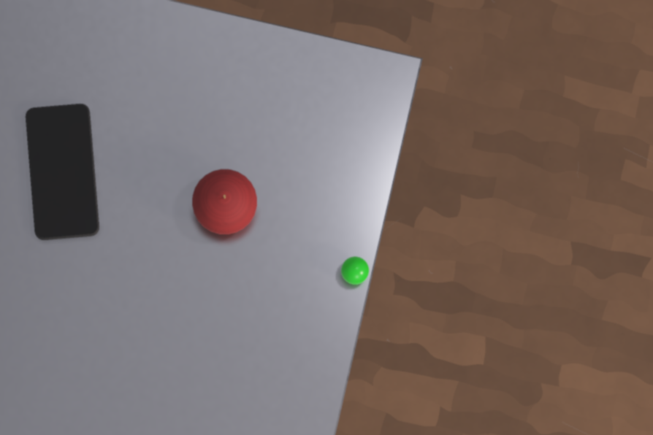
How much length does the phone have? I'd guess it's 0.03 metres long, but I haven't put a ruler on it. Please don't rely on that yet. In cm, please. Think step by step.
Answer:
Depth ≈ 325.3 cm
Edge pixels: (56, 105), (67, 238)
Apparent span = sqrt((67 - 56)^2 + (238 - 105)^2) = 133 px
Focal length ≈ 2920 px
True span = depth * apparent span / focal length = 325.3 * 133 / 2920 = 14.8 cm
